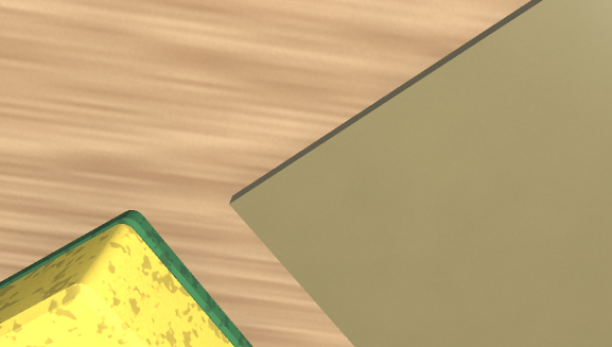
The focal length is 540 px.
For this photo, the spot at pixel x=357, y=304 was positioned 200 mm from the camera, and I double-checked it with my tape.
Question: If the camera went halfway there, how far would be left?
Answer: 100 mm

